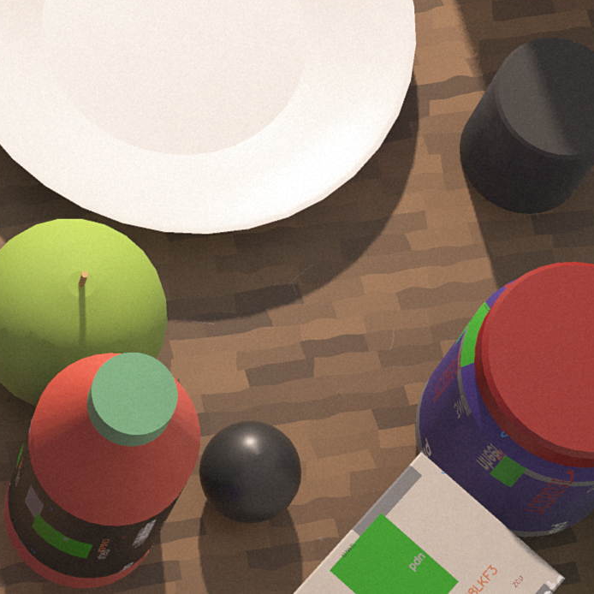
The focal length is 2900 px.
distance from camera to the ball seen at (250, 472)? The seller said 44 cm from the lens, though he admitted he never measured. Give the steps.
Actual size ≈ 3.9 cm
Opposite edges: (214, 436), (286, 508)
Apparent size = sqrt((286 - 214)^2 + (508 - 436)^2) = 102 px
Distance = focal length * actual size / apparent size = 2900 * 3.9 / 102 = 110.9 cm
